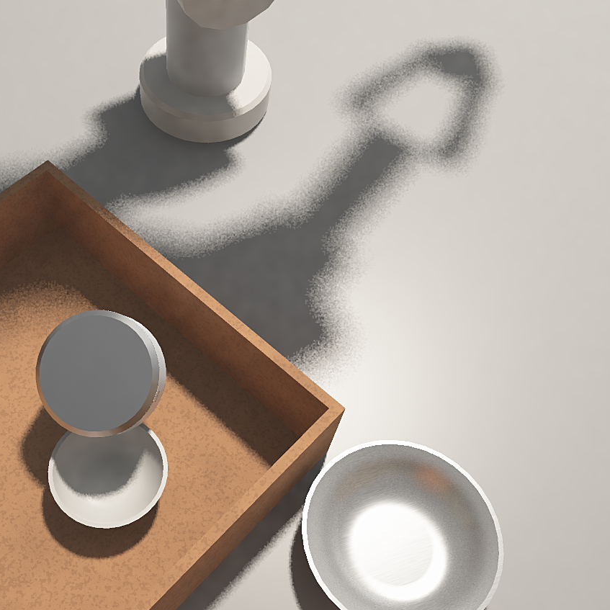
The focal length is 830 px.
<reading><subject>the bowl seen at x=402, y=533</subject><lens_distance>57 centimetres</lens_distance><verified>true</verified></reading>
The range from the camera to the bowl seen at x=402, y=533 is 57 centimetres.
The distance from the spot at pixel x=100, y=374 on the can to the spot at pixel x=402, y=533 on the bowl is 23 centimetres.
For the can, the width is 9 centimetres.
